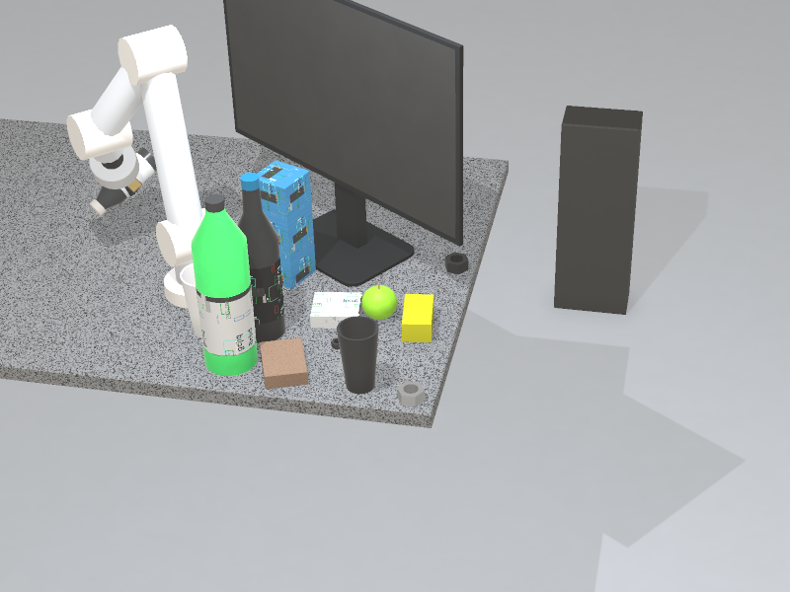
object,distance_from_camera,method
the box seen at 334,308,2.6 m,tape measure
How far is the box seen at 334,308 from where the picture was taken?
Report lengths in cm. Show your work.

Depth ≈ 260.0 cm, as given
There's nothing to calculate: the depth is 260.0 cm.
